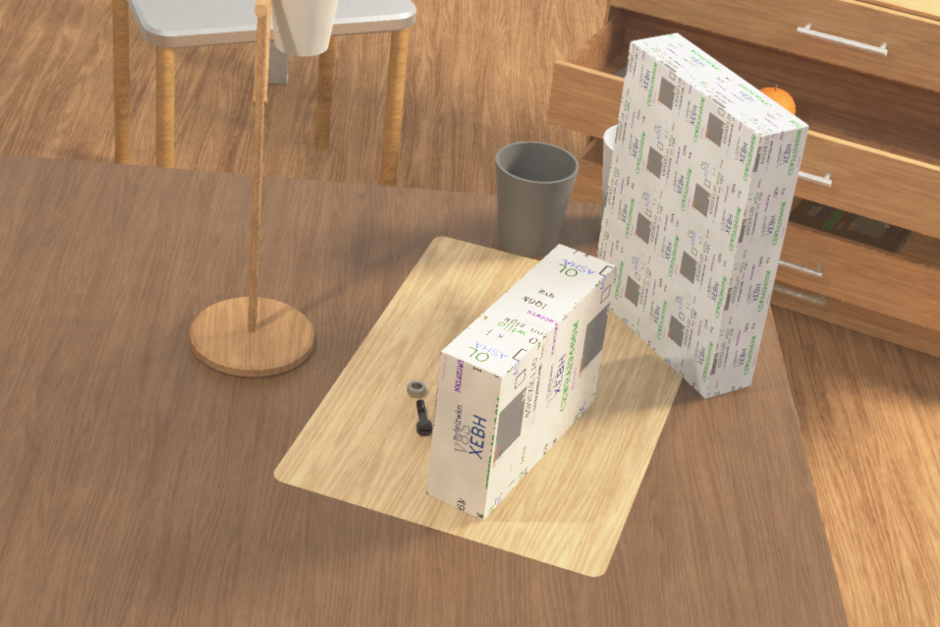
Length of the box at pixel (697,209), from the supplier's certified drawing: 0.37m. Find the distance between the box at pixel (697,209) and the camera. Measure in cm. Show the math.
True size ≈ 37.0 cm (your figure)
Edges: (659, 355), (723, 66)
Size in pixels = √((723 − 659)² + (355 − 66)²) = 296 px
Focal length ≈ 1750 px
Distance = focal length × true size / size in pixels = 1750 × 37.0 / 296 = 218.8 cm
